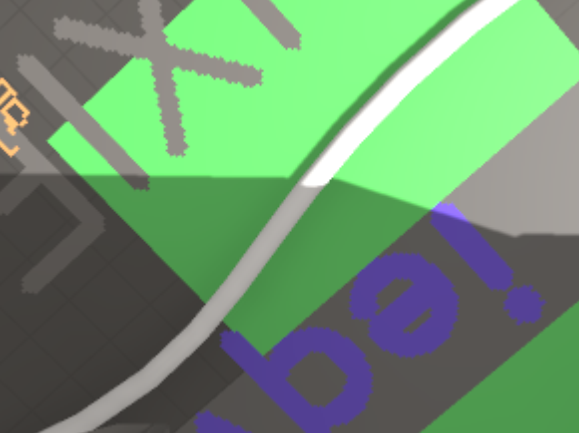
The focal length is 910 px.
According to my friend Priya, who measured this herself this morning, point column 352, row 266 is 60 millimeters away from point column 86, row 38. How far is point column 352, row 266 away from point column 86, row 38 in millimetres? 60 mm.
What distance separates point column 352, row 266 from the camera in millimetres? 164 mm.
